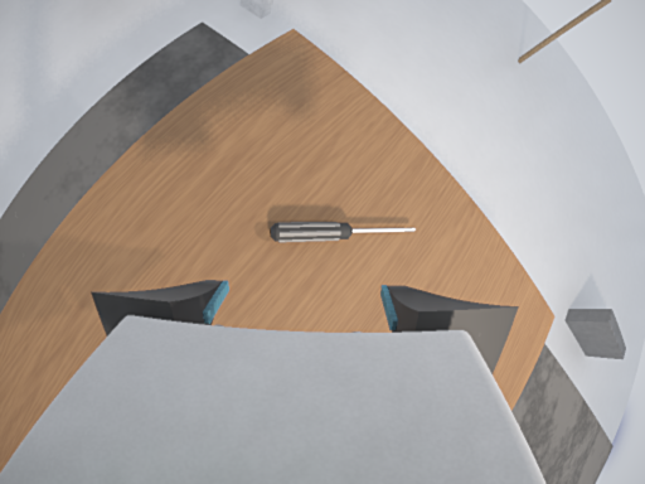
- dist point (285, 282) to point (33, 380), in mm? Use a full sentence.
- Going straight from point (285, 282) to point (33, 380) covers 207 mm.
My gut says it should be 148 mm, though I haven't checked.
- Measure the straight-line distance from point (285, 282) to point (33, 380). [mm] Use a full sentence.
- The direct distance between point (285, 282) and point (33, 380) works out to 207 mm.
